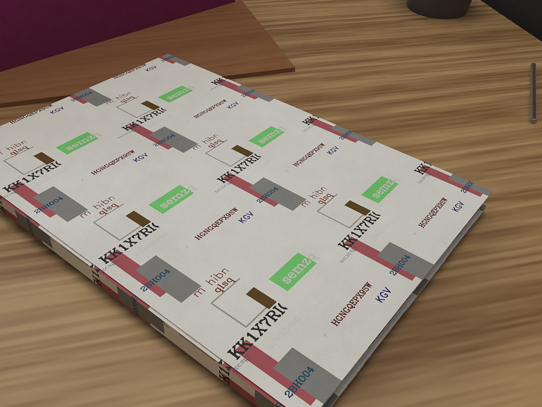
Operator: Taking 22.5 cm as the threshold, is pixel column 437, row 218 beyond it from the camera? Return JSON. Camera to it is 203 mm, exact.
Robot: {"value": false}
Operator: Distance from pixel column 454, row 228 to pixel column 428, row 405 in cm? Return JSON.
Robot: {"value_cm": 6.8}
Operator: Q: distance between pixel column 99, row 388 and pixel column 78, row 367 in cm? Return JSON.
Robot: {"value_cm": 1}
